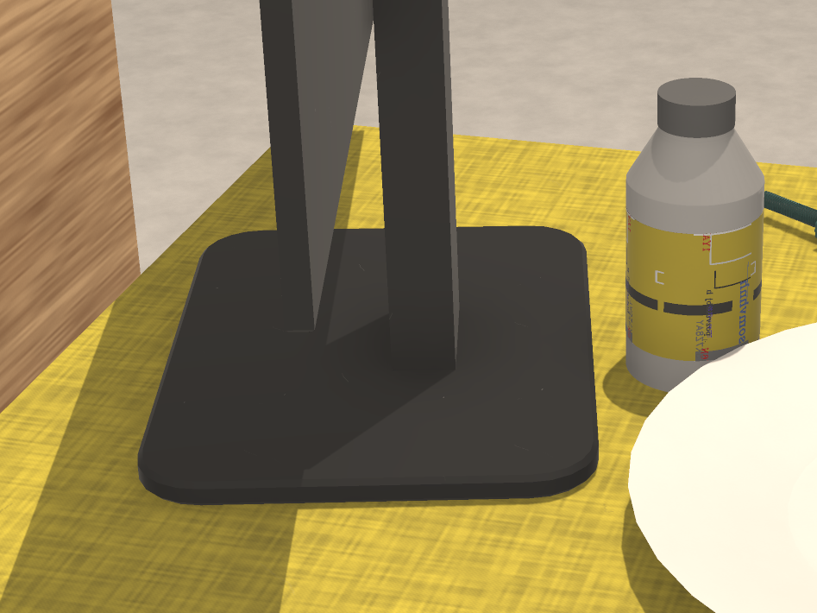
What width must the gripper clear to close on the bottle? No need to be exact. Around 5 centimetres
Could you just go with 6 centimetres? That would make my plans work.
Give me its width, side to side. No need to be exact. Around 5 centimetres
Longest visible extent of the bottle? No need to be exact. Around 11 centimetres
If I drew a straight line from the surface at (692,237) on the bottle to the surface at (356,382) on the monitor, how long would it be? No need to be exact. Around 14 centimetres
